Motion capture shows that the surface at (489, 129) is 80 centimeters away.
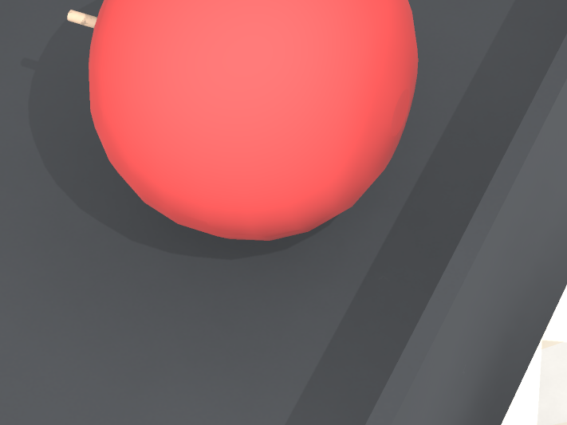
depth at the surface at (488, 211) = 64.2 centimeters
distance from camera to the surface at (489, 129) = 80 centimeters
